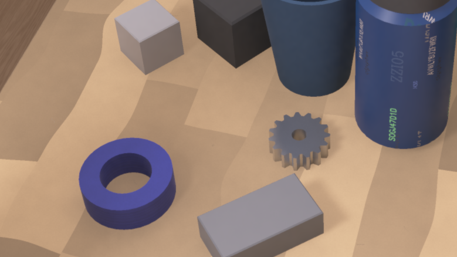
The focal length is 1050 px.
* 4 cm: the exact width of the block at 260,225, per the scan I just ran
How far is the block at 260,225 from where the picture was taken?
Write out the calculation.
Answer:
Actual size ≈ 4.0 cm (your figure)
Edge pixels: (247, 194), (276, 255)
Size in pixels = √((276 - 247)² + (255 - 194)²) = 68 px
Depth = focal length · actual size / size in pixels = 1050 · 4.0 / 68 = 61.8 cm
